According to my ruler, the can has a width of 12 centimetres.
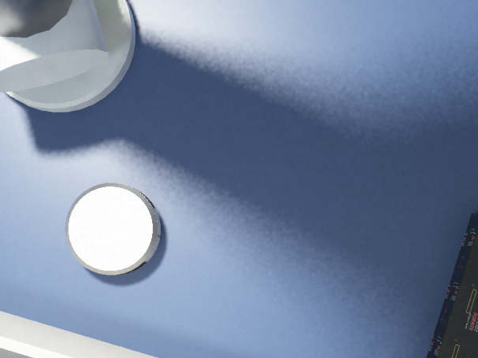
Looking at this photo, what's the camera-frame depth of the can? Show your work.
Actual size = 12.0 cm (given)
Edge pixels: (65, 228), (160, 228)
Size in the image = 160 - 65 = 95 px
Focal length ≈ 1160 px
Distance = focal length * actual size / size in the image = 1160 * 12.0 / 95 = 146.5 cm
